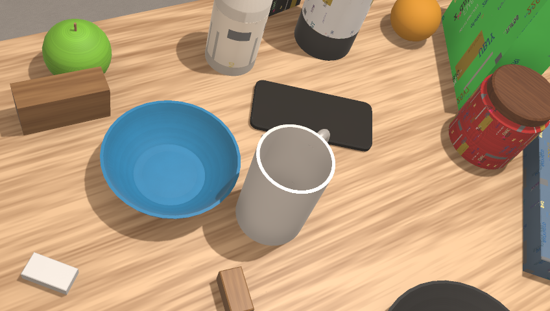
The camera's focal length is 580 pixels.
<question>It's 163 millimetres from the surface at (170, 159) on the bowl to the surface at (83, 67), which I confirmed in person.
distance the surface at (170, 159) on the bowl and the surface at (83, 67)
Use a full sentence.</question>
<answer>Measured in 3D, the distance from the surface at (170, 159) on the bowl to the surface at (83, 67) is 163 millimetres.</answer>
